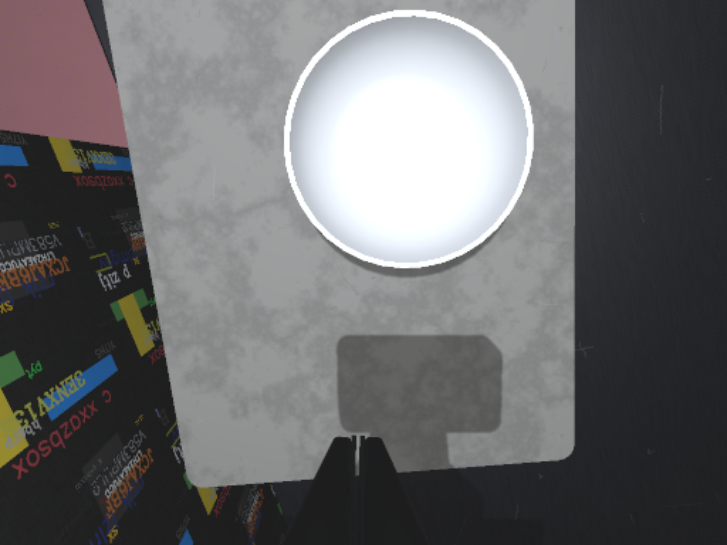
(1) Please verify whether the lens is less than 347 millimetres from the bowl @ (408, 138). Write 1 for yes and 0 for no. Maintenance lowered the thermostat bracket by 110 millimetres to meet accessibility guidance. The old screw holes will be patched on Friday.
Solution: 1.
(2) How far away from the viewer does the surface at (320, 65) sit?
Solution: Depth: 254 millimetres.
